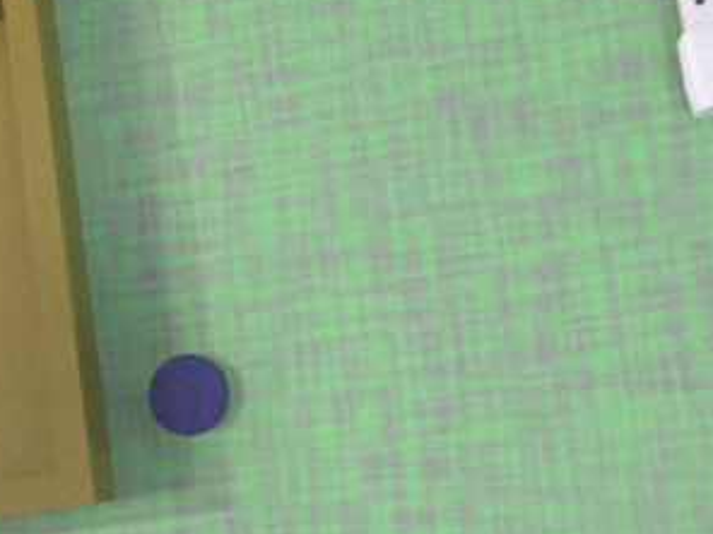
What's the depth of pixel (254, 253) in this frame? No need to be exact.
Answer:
0.24 m
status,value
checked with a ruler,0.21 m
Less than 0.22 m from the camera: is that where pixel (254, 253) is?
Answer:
yes
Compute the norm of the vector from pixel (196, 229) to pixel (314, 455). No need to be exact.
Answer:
0.05 m
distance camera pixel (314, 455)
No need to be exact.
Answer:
0.2 m
